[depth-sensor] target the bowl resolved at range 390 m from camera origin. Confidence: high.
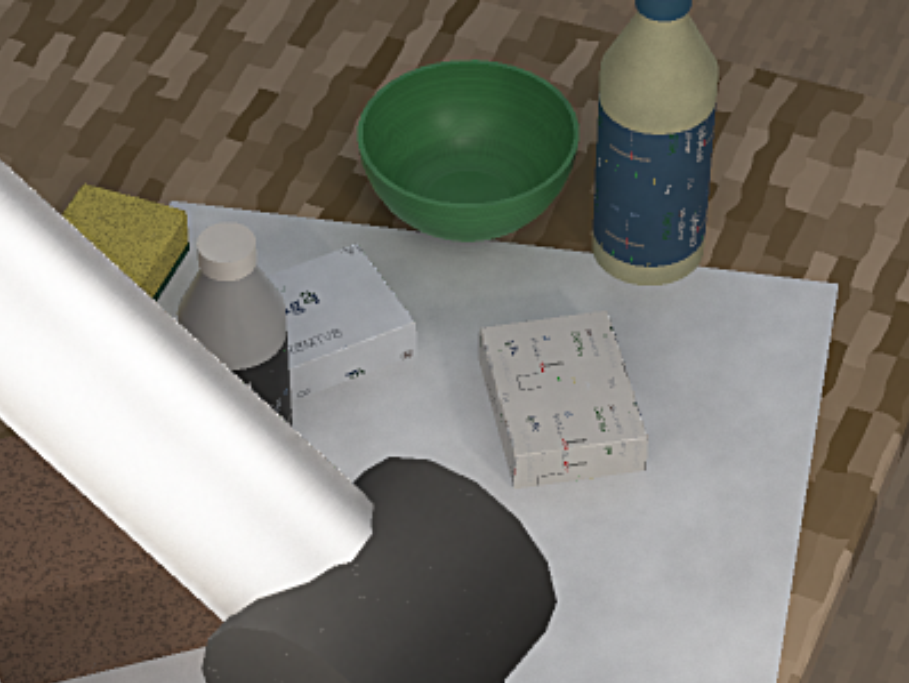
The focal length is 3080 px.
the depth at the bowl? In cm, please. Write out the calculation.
390 m can't be right, so I'll go by the picture.
True size ≈ 12.5 cm
Opposite edges: (359, 150), (576, 150)
Apparent size = 576 − 359 = 217 px
Distance = focal length × true size ÷ apparent size = 3080 × 12.5 ÷ 217 = 177.4 cm
